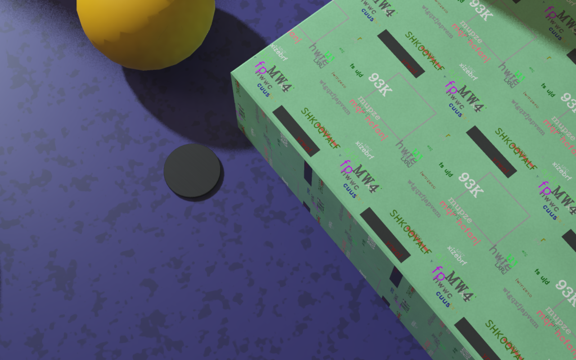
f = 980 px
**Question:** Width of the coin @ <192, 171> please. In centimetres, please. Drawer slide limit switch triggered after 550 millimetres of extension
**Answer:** 2.5 centimetres.

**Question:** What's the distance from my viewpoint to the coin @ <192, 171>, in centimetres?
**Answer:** 43.1 centimetres.

